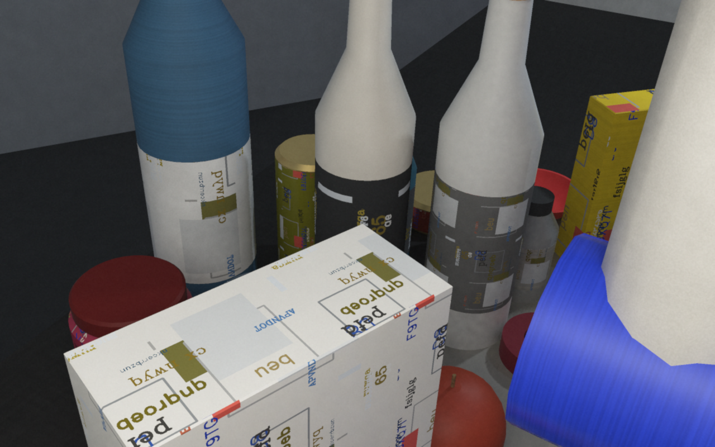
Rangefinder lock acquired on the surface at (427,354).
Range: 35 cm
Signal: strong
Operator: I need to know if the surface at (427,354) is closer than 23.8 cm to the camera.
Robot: no
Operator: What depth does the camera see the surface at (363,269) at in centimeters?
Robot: 34.4
